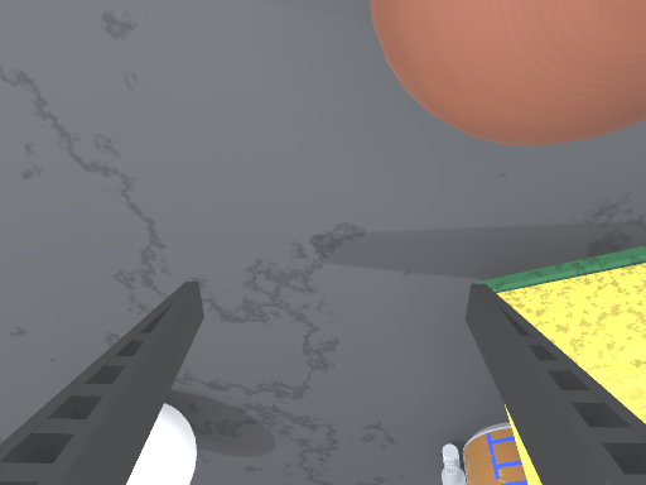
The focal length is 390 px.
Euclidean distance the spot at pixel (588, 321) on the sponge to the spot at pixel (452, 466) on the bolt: 128 mm
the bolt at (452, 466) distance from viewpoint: 197 mm
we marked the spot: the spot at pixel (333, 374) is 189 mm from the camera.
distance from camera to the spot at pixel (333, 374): 189 mm
